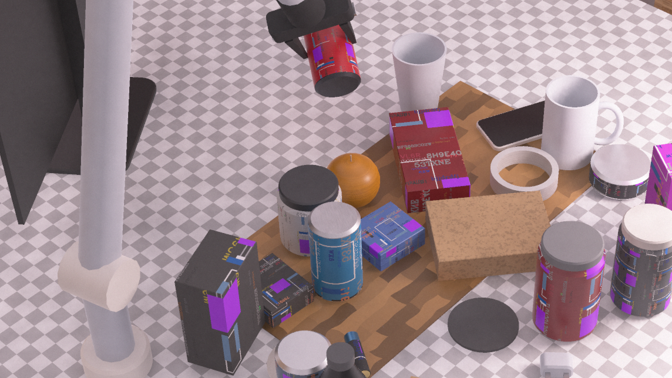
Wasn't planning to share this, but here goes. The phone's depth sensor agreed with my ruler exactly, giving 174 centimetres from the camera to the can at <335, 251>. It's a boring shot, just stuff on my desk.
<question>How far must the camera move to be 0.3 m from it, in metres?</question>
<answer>1.44 m</answer>
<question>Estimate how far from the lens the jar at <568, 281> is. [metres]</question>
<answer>1.67 m</answer>
